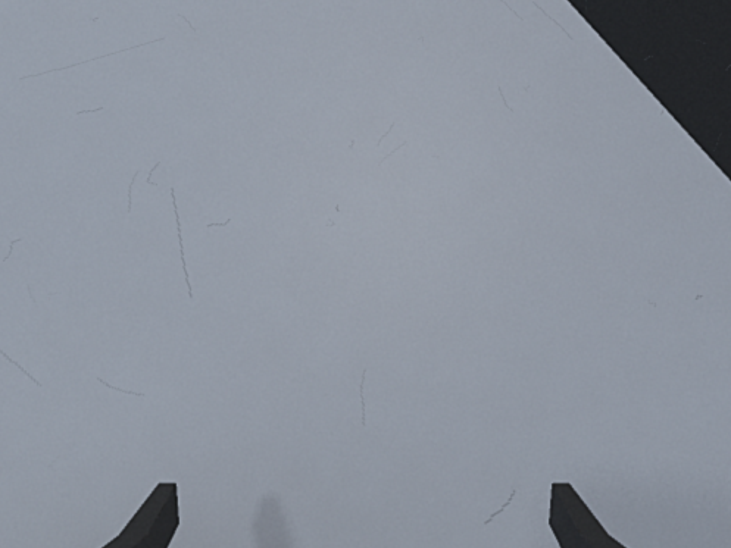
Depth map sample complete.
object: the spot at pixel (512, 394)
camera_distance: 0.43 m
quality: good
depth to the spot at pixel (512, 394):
0.43 m
